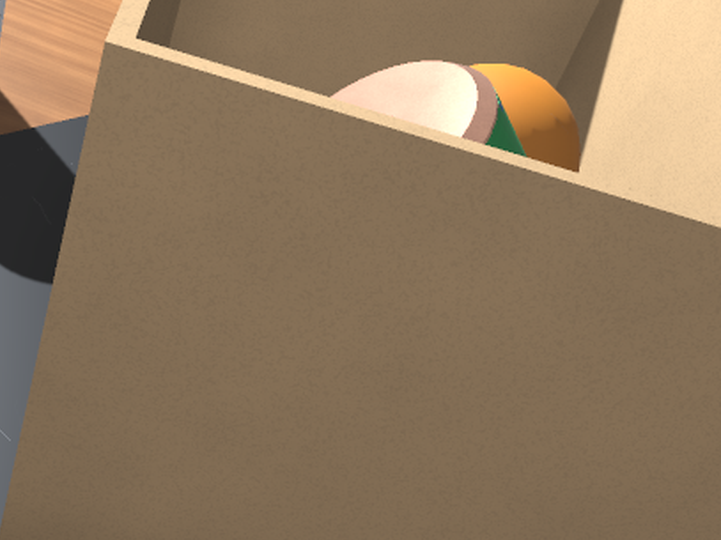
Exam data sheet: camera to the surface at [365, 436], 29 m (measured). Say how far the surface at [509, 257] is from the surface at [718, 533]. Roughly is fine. About 12 cm.
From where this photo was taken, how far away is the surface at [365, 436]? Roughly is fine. Roughly 29 cm. The 29 m figure must have the wrong number or unit.
